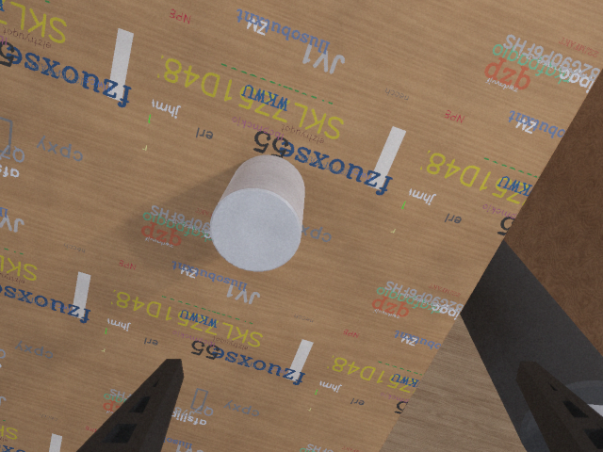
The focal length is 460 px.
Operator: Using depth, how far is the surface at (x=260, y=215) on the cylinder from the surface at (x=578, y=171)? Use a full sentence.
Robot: The surface at (x=260, y=215) on the cylinder and the surface at (x=578, y=171) are 77.4 cm apart.
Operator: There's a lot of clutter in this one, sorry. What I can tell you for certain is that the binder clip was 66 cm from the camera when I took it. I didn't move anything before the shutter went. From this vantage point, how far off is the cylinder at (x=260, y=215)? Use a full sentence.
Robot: Seen from the camera, the cylinder at (x=260, y=215) lies at a depth of 23.8 cm.
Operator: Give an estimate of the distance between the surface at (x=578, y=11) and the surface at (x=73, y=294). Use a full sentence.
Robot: The direct distance between the surface at (x=578, y=11) and the surface at (x=73, y=294) works out to 37.2 cm.
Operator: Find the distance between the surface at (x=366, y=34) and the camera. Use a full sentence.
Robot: The depth of the surface at (x=366, y=34) is 26.2 cm.
